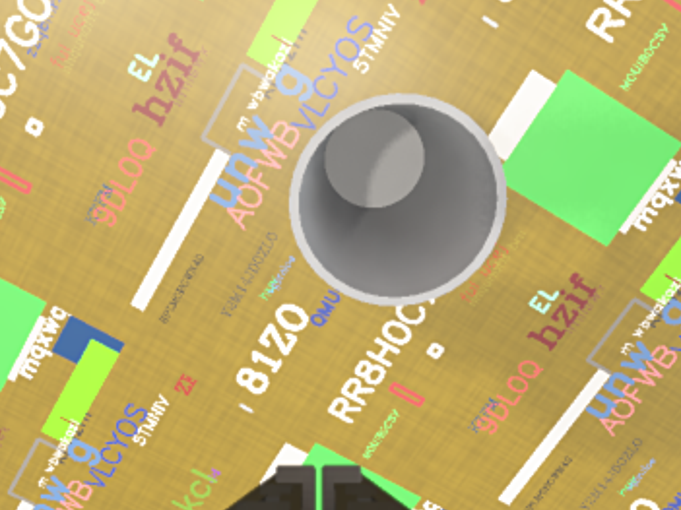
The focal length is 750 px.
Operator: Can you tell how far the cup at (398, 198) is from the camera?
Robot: Estimated at 32.6 centimetres.
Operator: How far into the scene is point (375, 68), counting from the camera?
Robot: About 31.3 centimetres from the camera.
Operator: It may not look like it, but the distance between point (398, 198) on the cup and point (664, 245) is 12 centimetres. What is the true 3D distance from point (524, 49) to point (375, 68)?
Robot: It comes to 6.1 centimetres.
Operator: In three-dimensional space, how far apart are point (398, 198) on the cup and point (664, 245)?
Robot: No need to estimate: it's 12 centimetres.
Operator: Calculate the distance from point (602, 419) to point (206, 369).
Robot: Straight line: 18.8 centimetres.
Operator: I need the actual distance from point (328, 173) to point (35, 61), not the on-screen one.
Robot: It comes to 12.9 centimetres.
